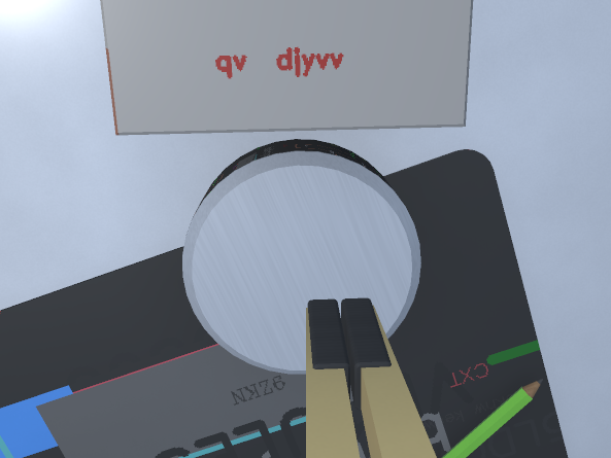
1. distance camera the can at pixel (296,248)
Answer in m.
0.201 m
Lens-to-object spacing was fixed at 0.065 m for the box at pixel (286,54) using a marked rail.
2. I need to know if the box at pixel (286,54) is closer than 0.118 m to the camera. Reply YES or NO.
YES
